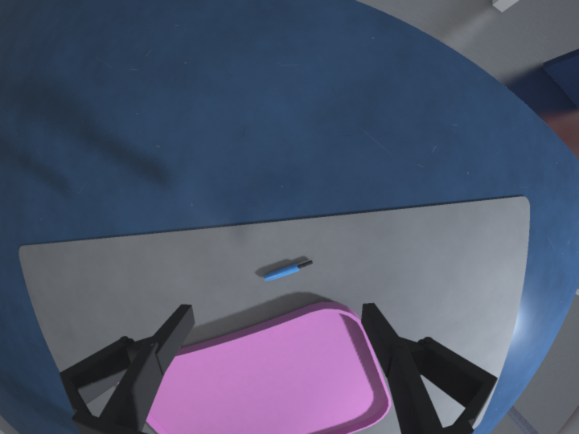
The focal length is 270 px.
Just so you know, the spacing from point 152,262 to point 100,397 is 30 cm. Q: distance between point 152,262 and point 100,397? It's 30 cm.
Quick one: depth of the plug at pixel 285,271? Depth: 25.9 cm.
